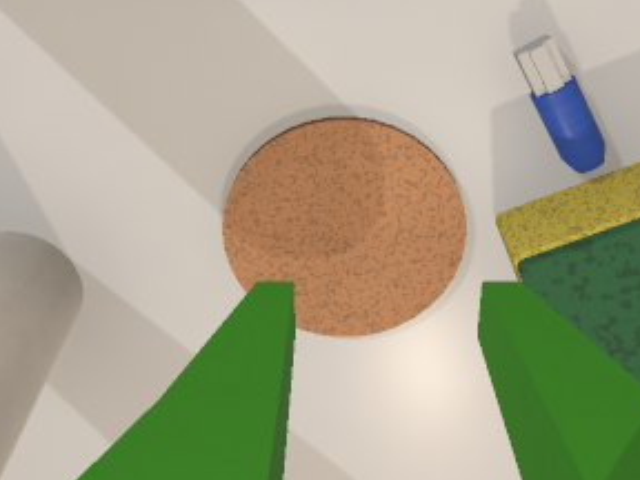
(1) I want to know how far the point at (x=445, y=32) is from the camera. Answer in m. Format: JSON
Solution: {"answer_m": 0.189}
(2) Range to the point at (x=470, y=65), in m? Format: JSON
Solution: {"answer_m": 0.194}
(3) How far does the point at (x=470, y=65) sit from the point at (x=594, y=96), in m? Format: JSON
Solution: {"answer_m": 0.043}
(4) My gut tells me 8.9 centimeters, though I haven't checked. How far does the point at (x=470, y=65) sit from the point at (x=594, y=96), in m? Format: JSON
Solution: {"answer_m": 0.043}
